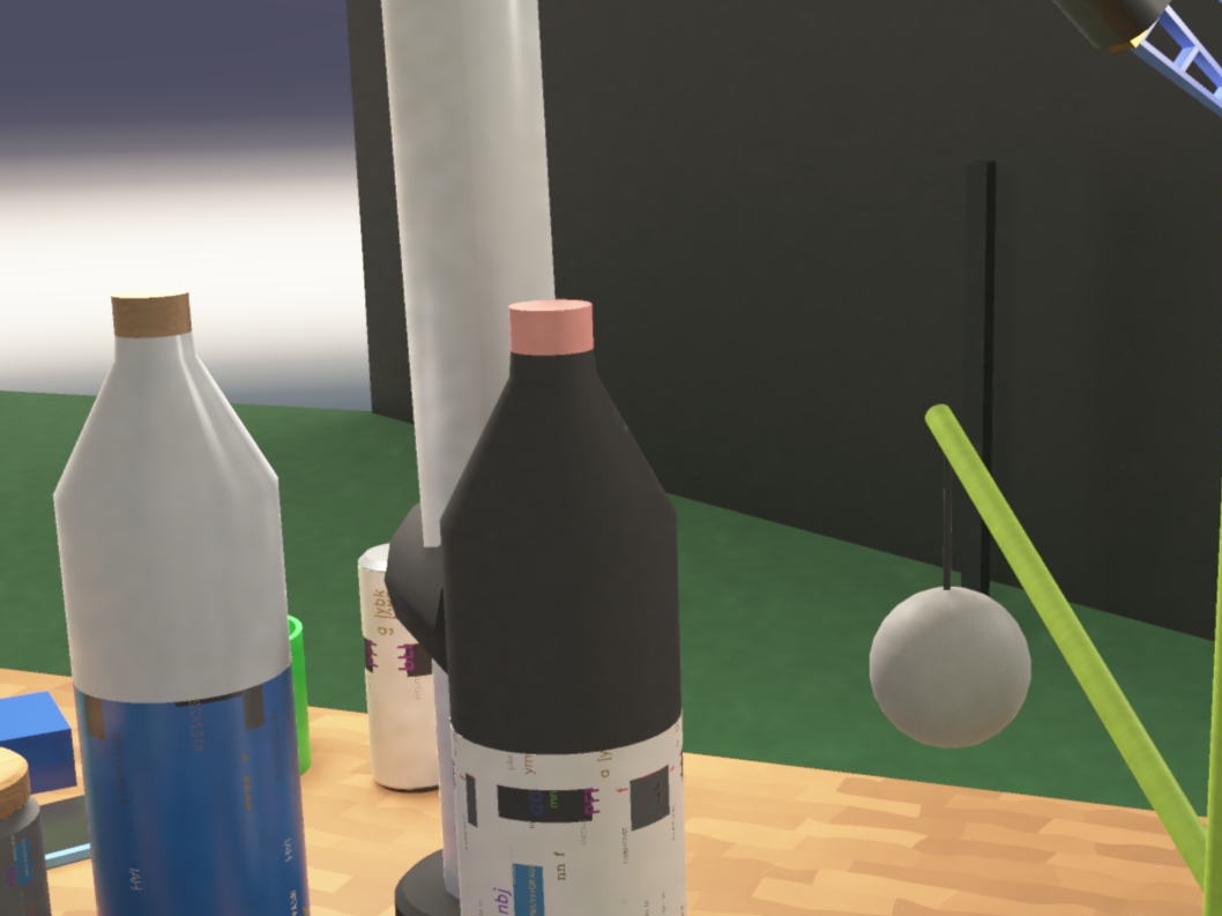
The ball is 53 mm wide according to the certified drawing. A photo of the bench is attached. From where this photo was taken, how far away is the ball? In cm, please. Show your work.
Physical size ≈ 5.3 cm, as given
Endpoints: (893, 610), (1006, 724)
Size in the image = √((1006 - 893)² + (724 - 610)²) = 161 px
Focal length ≈ 1880 px
Depth = focal length · physical size / size in the image = 1880 · 5.3 / 161 = 61.9 cm
